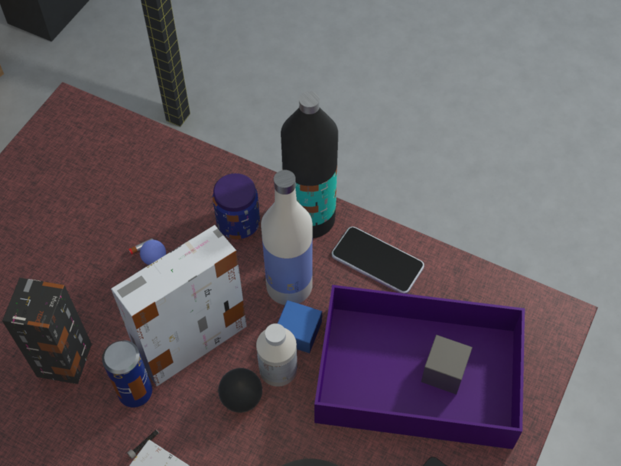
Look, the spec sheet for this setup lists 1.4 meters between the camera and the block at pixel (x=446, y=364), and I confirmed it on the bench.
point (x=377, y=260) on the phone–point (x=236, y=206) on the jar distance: 0.26 meters
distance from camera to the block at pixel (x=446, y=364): 1.4 meters
